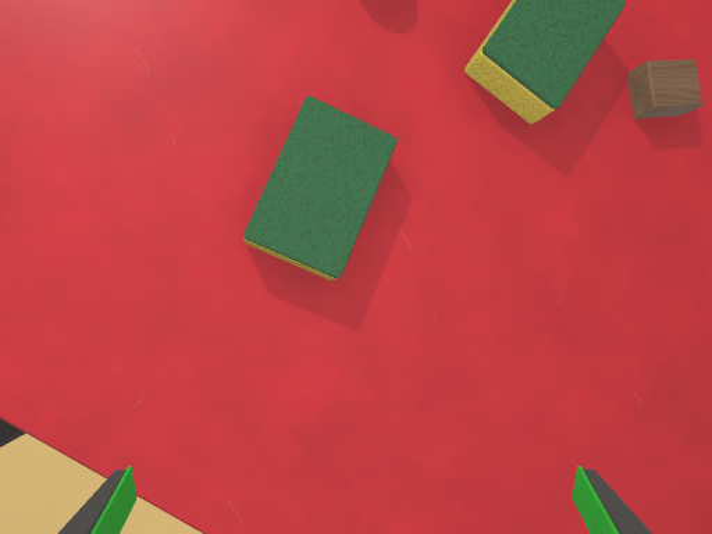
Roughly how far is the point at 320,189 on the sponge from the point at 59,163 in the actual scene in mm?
179
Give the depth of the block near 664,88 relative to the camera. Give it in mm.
442
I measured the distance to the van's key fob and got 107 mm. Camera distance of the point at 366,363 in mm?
402
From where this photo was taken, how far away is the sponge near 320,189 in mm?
372
